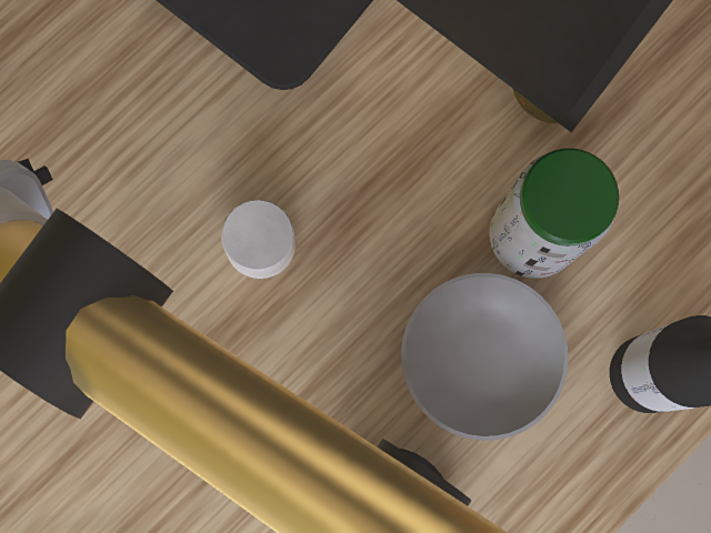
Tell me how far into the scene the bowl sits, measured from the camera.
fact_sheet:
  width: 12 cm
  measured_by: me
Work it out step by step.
Actual span = 12.0 cm (as stated)
Edges: (409, 319), (558, 393)
Span in pixels = √((558 - 409)² + (393 - 319)²) = 166 px
Focal length ≈ 1220 px
Distance from the camera = focal length × actual span / span in pixels = 1220 × 12.0 / 166 = 88.2 cm
